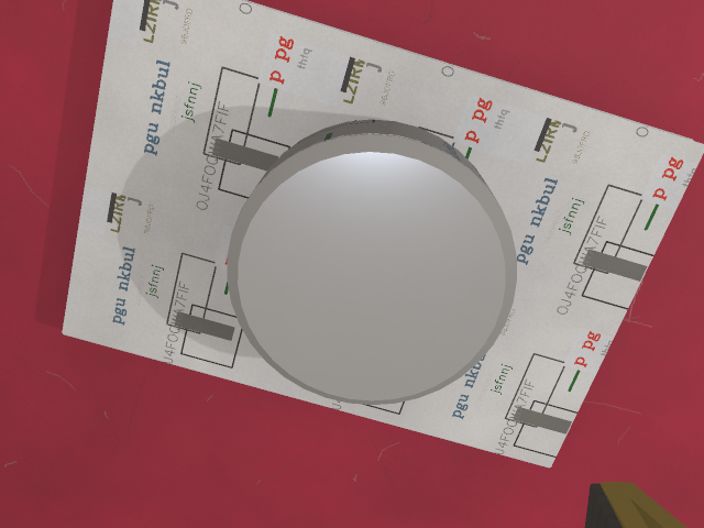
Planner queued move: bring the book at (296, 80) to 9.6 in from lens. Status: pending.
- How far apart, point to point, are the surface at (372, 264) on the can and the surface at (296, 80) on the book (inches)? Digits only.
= 2.5
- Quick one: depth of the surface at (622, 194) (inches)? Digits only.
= 8.6
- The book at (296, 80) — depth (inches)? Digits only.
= 8.2
